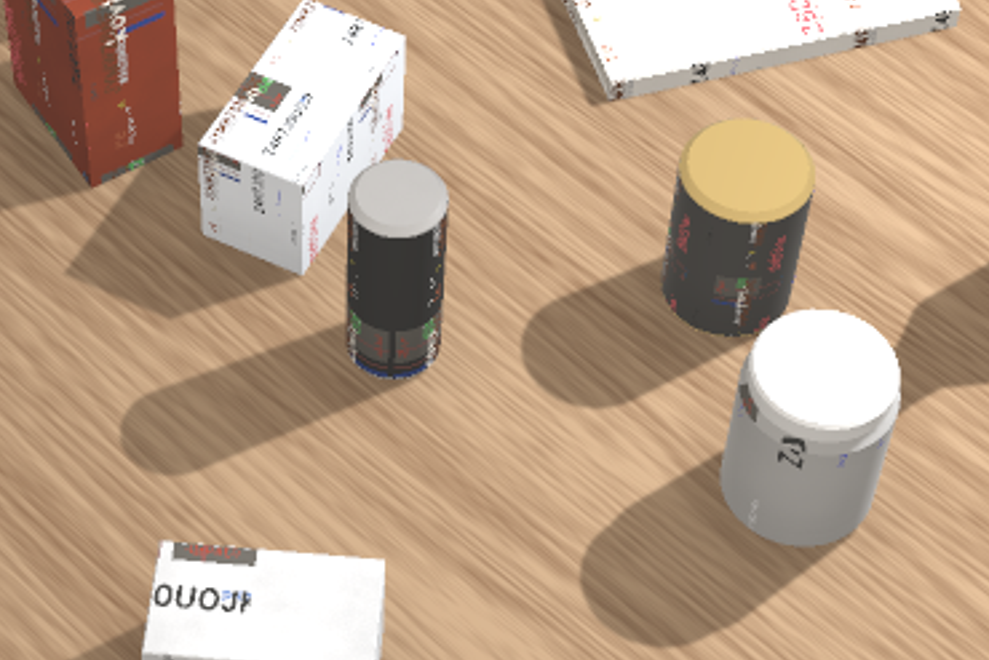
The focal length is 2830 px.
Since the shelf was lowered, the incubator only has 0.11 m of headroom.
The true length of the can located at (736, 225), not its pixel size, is 0.12 m.
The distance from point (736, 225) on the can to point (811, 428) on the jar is 0.14 m.
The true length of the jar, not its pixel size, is 0.13 m.
